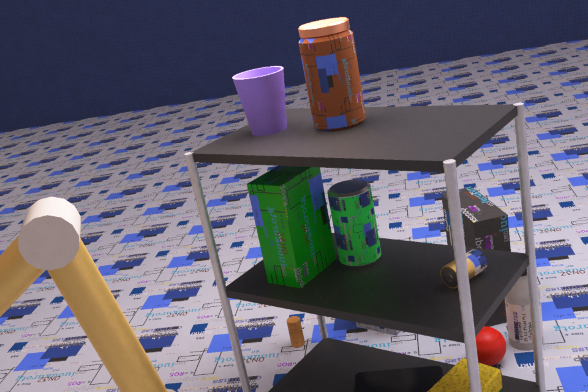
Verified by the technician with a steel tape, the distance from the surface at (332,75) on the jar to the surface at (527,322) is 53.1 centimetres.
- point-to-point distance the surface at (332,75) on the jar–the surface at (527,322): 53.1 centimetres
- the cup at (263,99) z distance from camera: 97.1 centimetres
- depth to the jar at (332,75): 91.5 centimetres
